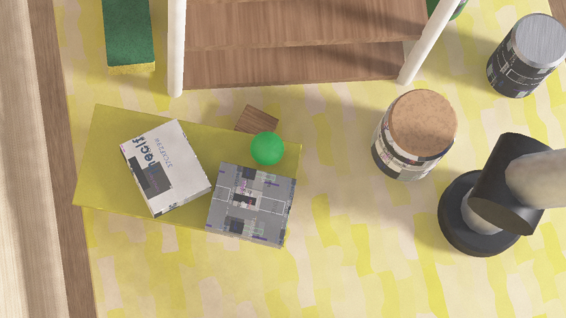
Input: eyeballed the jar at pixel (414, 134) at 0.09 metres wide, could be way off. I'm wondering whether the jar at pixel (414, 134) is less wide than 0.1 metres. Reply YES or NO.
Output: YES
